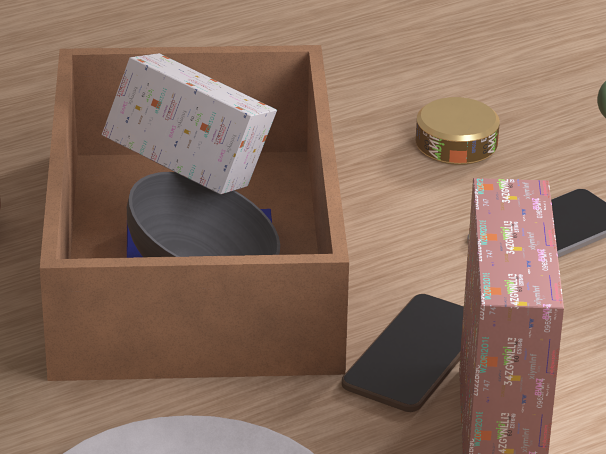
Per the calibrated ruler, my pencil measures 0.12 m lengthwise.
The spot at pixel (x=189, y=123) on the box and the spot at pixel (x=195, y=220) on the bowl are 0.1 m apart.
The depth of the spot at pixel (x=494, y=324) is 1.55 m.
